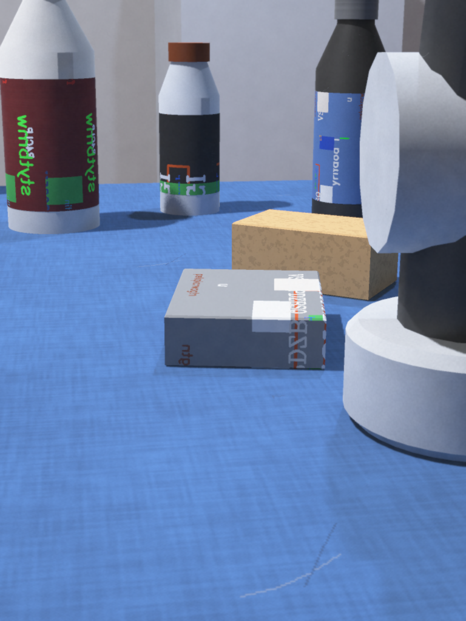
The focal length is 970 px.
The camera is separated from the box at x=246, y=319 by 387 millimeters.
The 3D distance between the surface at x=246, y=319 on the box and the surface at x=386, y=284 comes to 149 millimeters.
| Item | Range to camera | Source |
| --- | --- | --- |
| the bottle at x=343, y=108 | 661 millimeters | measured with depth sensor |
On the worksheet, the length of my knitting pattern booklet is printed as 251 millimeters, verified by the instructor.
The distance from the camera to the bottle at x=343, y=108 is 661 millimeters.
